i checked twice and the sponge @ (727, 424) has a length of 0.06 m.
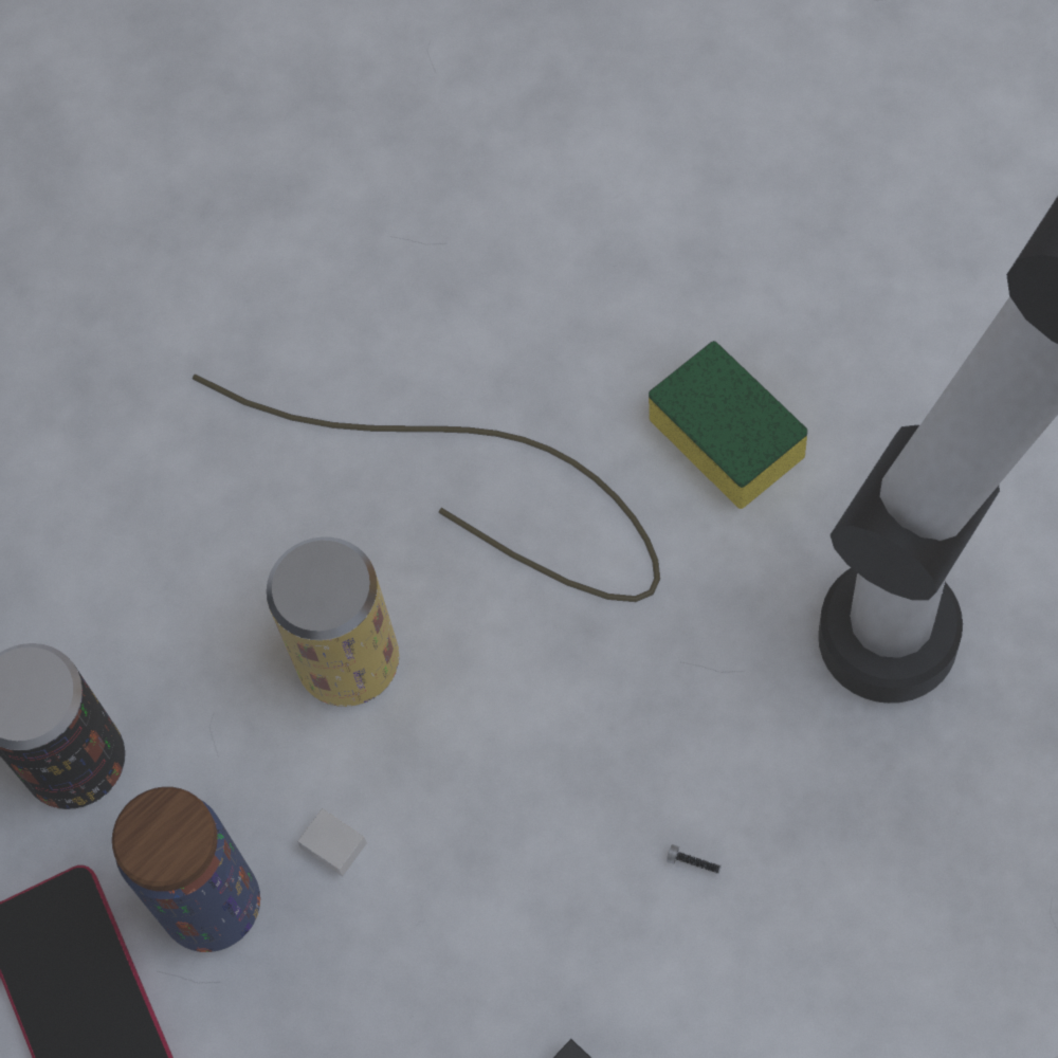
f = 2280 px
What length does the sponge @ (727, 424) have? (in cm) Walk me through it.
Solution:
Physical span = 6.0 cm (from the question)
Answer: 6.0 cm
